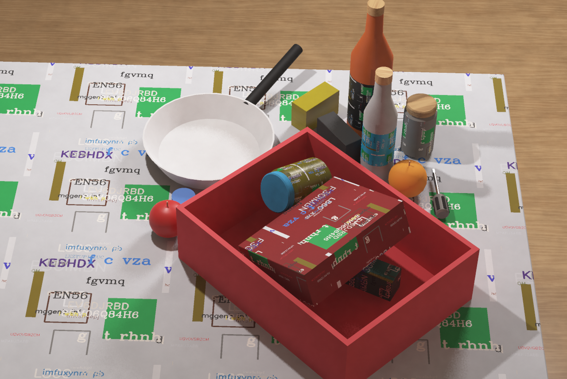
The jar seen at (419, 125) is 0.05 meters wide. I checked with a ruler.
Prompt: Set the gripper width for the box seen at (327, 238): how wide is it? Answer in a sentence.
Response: For the box seen at (327, 238), the width is 0.19 meters.

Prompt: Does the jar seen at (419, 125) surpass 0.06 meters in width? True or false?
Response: false

